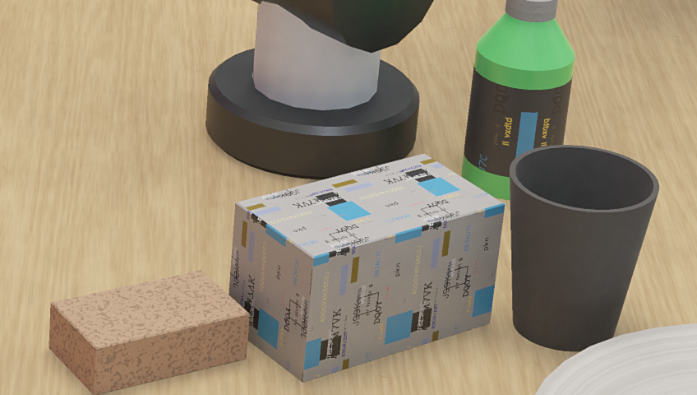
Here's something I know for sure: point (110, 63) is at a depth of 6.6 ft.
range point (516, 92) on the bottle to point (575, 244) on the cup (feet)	0.8
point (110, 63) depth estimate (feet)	6.6
